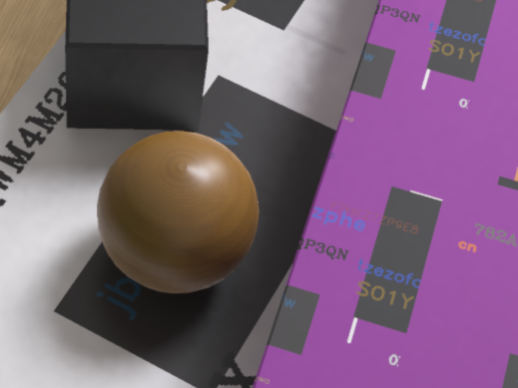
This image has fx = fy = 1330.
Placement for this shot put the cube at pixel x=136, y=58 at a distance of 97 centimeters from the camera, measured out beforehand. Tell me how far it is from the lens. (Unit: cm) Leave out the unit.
97
